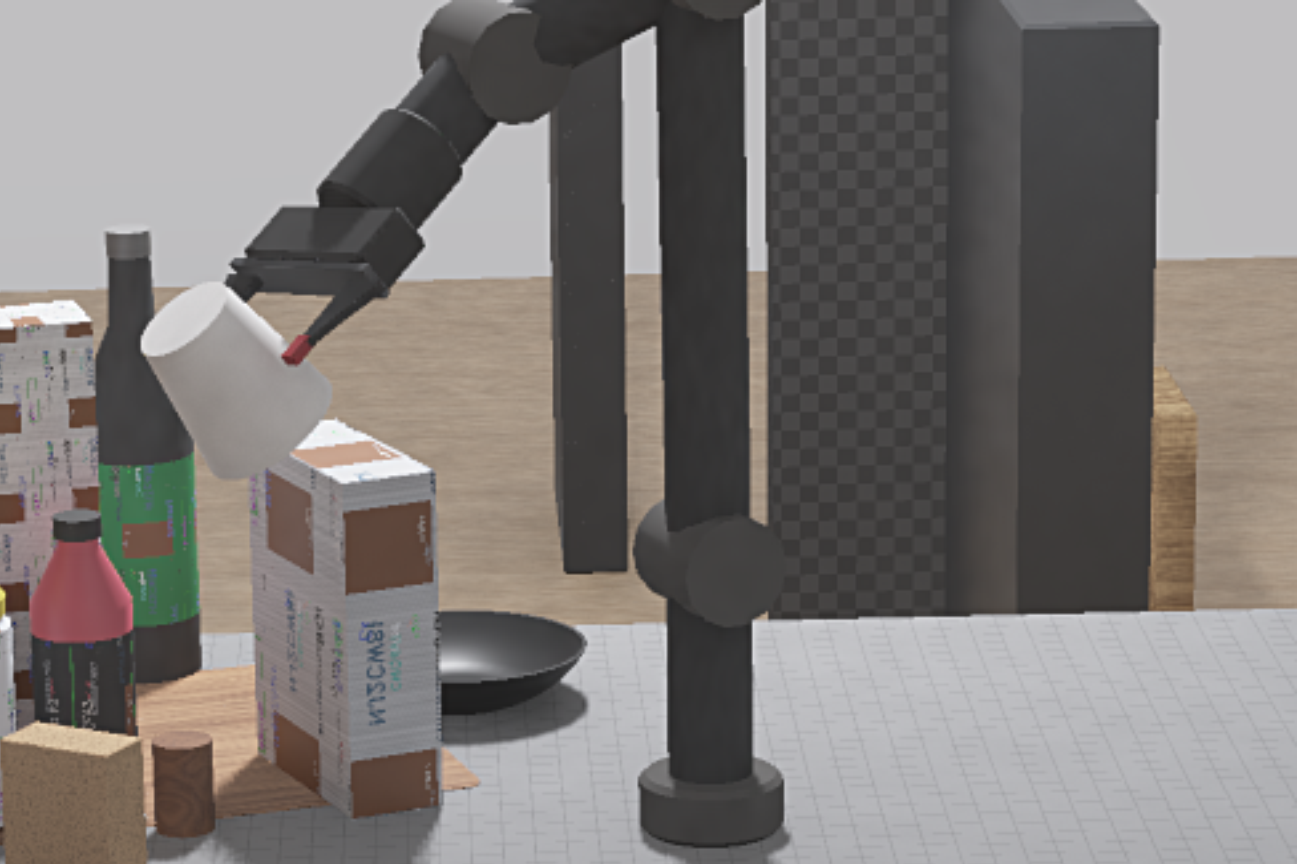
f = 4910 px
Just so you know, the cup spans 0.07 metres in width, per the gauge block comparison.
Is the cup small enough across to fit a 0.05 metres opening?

no

